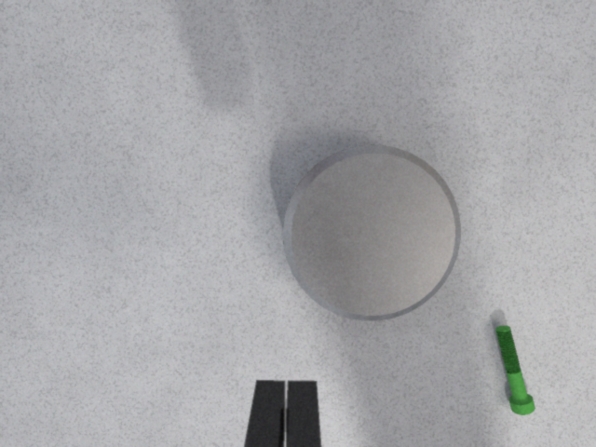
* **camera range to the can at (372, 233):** 9 inches
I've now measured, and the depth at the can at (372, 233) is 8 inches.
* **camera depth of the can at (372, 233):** 8 inches
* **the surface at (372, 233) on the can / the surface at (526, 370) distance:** 5 inches
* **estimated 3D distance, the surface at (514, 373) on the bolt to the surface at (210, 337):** 6 inches
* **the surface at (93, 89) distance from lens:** 9 inches
